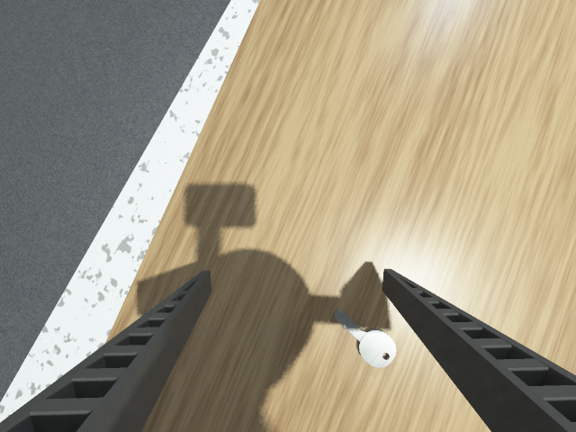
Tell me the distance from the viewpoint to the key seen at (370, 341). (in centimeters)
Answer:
14.4 cm
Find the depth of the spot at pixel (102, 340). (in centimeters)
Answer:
17.3 cm
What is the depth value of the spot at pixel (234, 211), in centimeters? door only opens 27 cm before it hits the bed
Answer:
17.1 cm
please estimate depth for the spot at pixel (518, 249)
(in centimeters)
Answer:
14.2 cm
